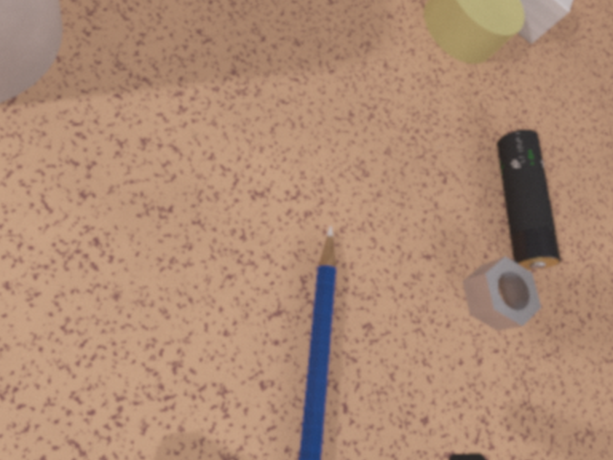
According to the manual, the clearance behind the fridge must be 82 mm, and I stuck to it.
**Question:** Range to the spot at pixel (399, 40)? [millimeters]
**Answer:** 238 mm

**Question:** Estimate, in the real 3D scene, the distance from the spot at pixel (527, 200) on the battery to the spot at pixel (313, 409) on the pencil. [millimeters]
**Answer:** 138 mm

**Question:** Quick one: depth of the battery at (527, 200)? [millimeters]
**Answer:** 210 mm

